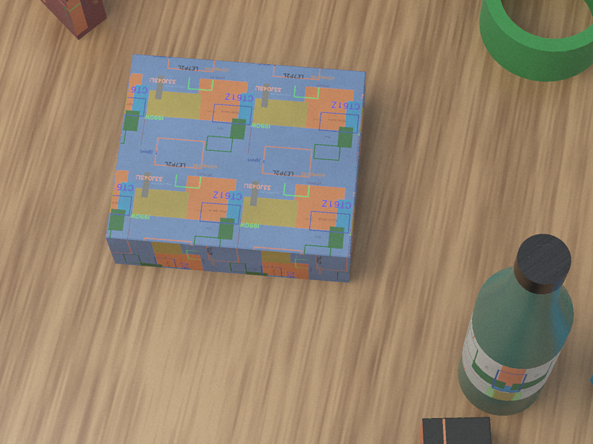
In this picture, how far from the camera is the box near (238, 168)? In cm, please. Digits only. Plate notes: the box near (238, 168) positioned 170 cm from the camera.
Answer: 170
